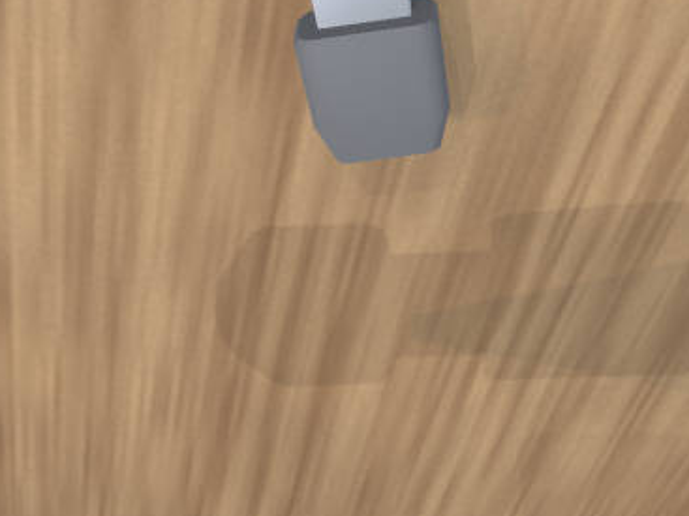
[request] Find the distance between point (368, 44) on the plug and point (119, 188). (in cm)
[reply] About 4.9 centimetres.
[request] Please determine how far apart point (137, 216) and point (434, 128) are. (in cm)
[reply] Straight line: 5.1 centimetres.
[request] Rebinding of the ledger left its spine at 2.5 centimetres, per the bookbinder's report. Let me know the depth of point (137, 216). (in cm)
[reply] Roughly 13.4 centimetres from the viewpoint.
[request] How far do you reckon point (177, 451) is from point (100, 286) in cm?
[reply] My estimate is 4.2 centimetres.
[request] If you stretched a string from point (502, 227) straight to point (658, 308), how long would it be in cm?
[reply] Around 3.3 centimetres, point to point.
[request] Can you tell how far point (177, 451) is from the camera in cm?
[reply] 16.9 centimetres from the camera.
